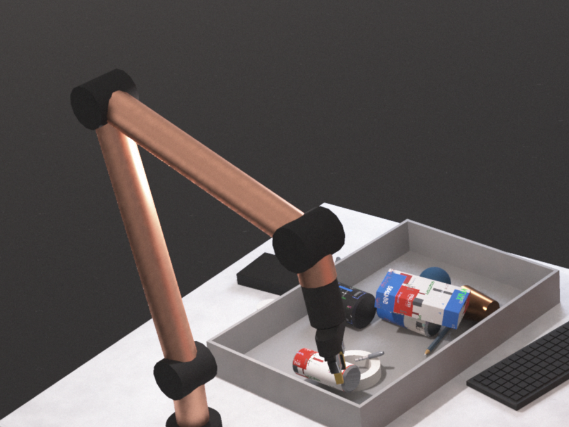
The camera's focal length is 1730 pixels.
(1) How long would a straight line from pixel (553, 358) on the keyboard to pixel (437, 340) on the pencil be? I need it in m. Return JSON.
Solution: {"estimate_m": 0.24}
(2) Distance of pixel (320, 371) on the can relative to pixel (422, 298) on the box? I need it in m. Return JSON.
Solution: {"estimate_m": 0.27}
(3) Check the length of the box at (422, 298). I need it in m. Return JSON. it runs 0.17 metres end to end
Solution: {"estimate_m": 0.17}
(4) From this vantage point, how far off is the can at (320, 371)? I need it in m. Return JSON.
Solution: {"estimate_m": 3.14}
